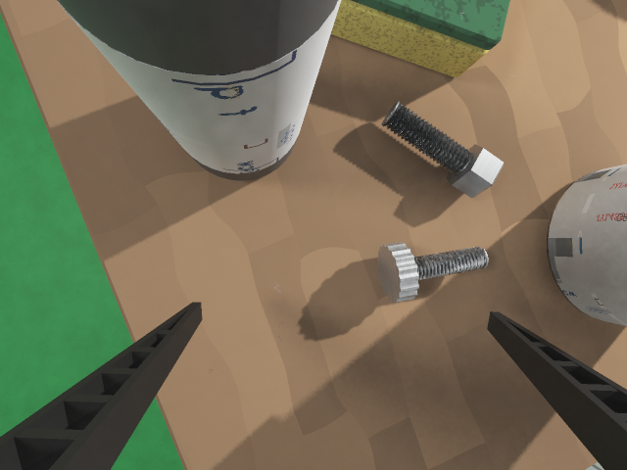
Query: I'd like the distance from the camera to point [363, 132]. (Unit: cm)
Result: 14.8
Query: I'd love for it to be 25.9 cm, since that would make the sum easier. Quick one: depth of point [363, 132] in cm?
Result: 14.8
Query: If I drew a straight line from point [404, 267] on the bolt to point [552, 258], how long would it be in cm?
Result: 8.1
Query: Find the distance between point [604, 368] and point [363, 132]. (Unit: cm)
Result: 16.5
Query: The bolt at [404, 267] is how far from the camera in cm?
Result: 12.5
